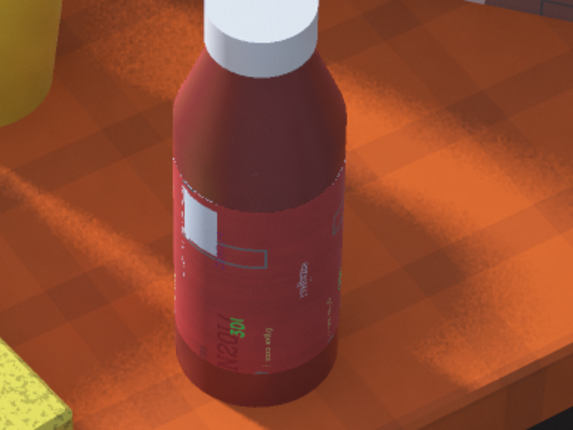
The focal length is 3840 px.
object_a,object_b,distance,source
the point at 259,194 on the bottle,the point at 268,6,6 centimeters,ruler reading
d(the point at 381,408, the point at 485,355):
4.1 centimeters
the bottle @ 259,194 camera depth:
115.1 centimeters
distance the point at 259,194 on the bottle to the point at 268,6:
6 centimeters
